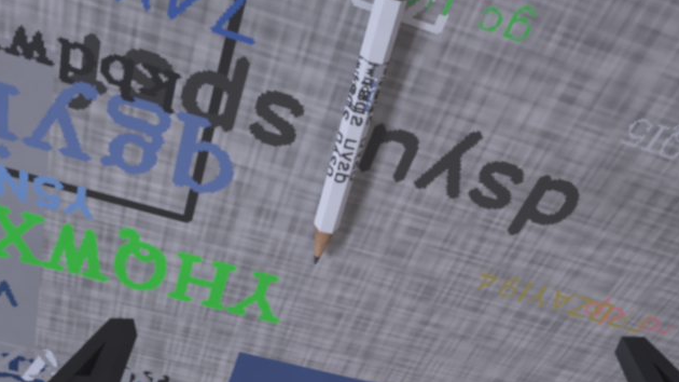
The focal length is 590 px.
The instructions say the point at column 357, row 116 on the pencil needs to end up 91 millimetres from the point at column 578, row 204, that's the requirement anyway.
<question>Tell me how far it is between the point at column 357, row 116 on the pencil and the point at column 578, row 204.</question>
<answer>88 millimetres.</answer>
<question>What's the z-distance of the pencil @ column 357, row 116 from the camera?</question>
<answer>183 millimetres.</answer>
